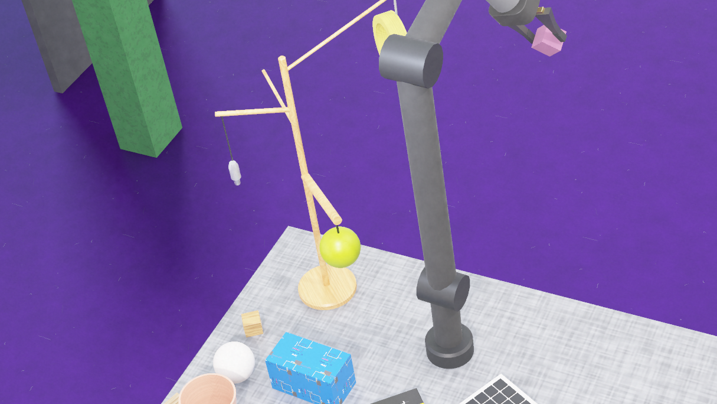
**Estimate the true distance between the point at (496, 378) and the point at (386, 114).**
The Euclidean distance from the point at (496, 378) to the point at (386, 114) measures 1.8 m.

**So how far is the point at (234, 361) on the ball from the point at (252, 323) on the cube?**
Measured point to point, the point at (234, 361) on the ball and the point at (252, 323) on the cube are 0.11 m apart.

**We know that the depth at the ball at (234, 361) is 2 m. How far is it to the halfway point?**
That would be 1 m.

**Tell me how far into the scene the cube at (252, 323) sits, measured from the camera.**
Along the camera's viewing axis, the cube at (252, 323) is 2.1 m out.

